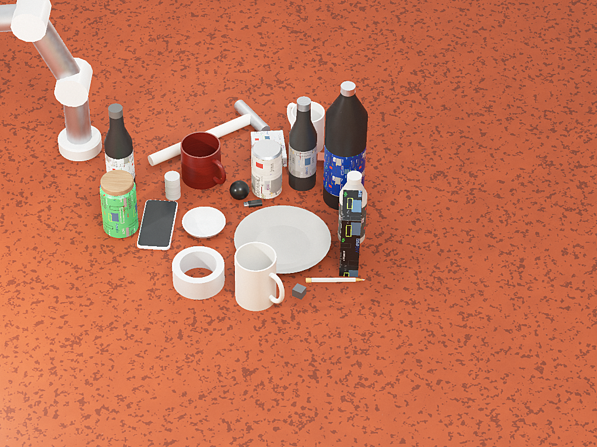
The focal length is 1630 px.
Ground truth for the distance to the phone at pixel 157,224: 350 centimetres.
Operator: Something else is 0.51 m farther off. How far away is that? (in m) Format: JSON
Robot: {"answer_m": 4.01}
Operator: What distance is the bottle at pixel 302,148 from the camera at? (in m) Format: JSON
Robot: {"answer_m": 3.51}
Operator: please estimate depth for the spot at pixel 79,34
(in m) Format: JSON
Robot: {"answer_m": 3.99}
